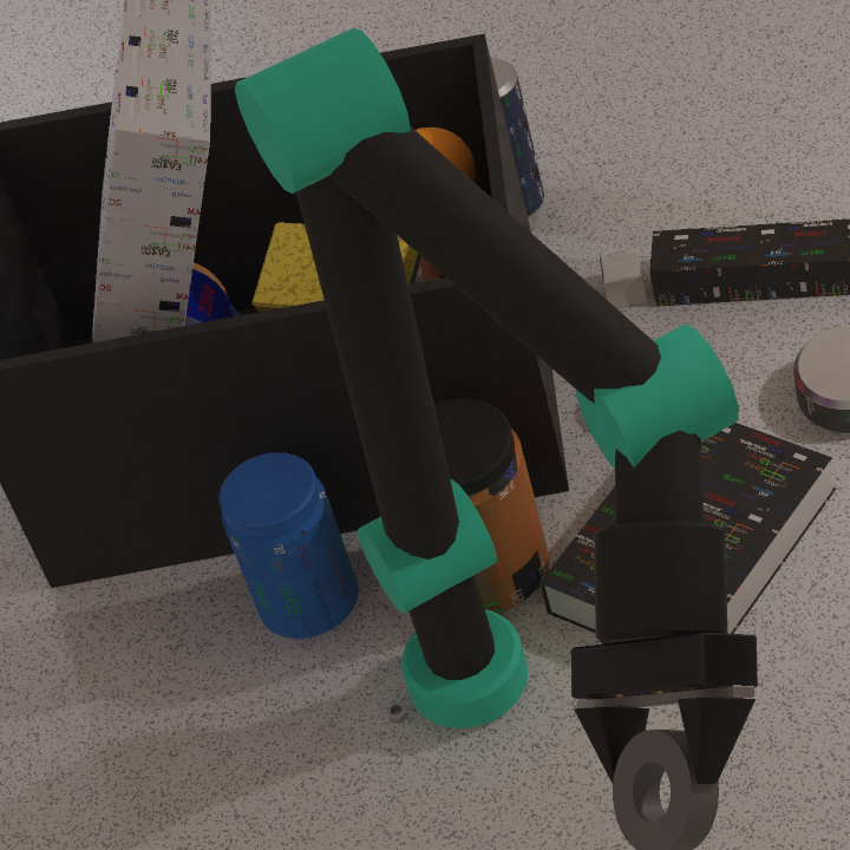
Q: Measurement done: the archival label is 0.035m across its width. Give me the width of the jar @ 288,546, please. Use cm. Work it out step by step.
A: Depth ≈ 177.2 cm
Endpoints: (240, 564), (336, 526)
Apparent size = √((336 − 240)² + (564 − 526)²) = 103 px
Focal length ≈ 2610 px
True size = depth × apparent size ÷ focal length = 177.2 × 103 ÷ 2610 = 7.0 cm
